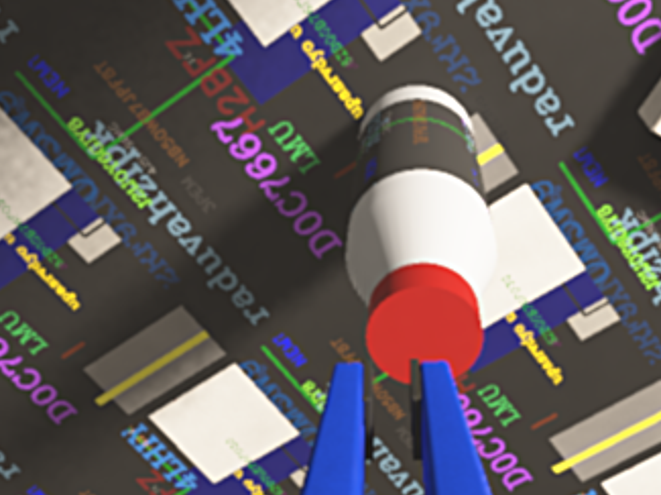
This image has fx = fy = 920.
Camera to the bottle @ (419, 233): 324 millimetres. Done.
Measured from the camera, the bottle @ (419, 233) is 324 millimetres away.
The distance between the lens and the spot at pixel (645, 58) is 439 millimetres.
